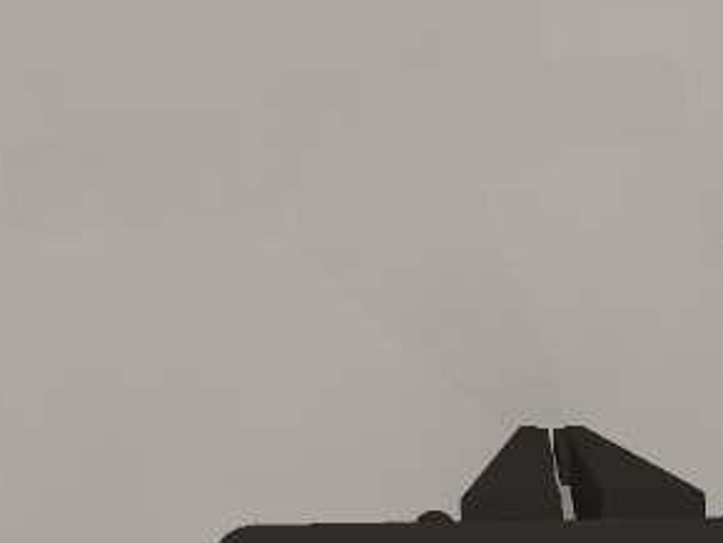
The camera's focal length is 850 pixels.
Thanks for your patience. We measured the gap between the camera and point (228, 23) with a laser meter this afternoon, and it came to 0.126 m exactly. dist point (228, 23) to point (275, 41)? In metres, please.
Straight line: 0.007 m.
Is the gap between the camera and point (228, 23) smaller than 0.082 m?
No
